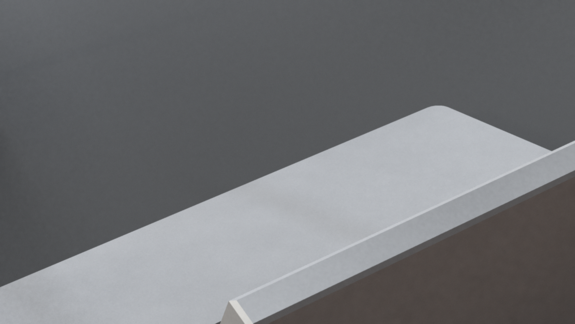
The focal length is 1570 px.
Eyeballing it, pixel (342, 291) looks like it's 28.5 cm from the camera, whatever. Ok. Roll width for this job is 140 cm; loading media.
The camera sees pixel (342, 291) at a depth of 32.1 cm.
